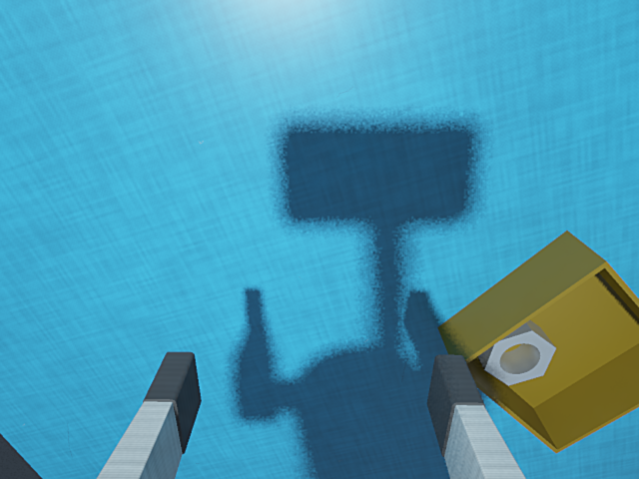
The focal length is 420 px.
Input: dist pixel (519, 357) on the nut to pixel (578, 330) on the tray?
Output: 3.6 centimeters
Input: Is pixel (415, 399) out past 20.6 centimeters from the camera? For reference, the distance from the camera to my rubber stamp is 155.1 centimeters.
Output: yep
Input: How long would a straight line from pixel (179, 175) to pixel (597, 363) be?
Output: 25.1 centimeters
